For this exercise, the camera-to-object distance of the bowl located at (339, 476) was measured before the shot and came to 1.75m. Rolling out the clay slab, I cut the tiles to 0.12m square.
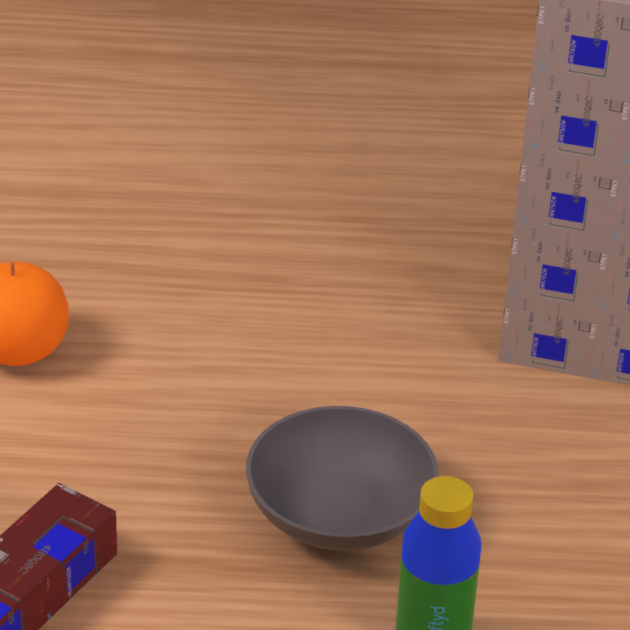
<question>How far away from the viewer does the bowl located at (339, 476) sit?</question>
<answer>1.75m</answer>
